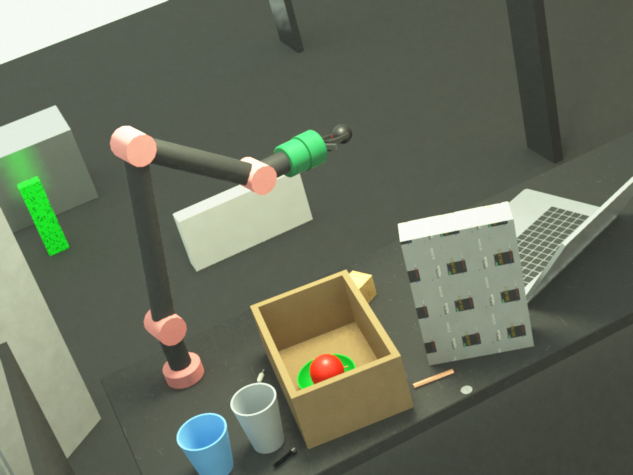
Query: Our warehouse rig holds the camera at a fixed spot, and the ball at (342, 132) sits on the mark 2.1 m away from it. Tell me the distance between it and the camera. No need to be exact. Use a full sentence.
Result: The depth of the ball at (342, 132) is 2.1 m.
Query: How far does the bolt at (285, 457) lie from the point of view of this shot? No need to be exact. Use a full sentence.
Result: In camera coordinates, the bolt at (285, 457) has a depth of 1.8 m.
